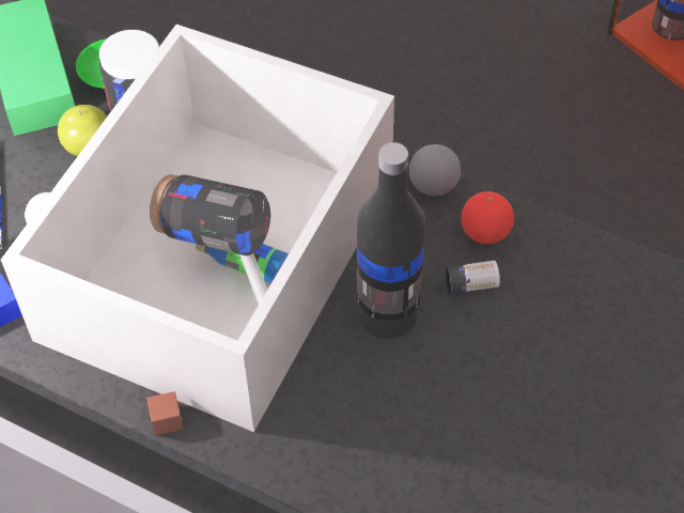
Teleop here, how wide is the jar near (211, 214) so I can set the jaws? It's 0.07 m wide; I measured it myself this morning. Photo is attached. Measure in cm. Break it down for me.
True size = 7.0 cm (your figure)
Answer: 7.0 cm
